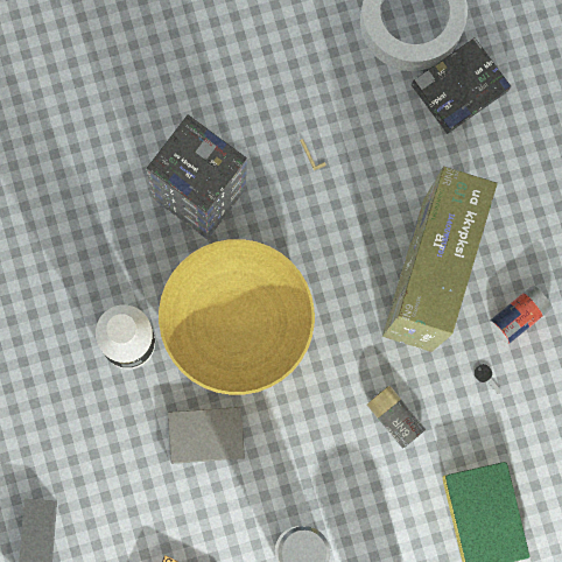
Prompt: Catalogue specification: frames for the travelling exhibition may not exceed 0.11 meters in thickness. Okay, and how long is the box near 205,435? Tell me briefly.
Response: About 0.08 meters.

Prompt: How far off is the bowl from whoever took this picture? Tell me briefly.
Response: Close to 2.26 meters.

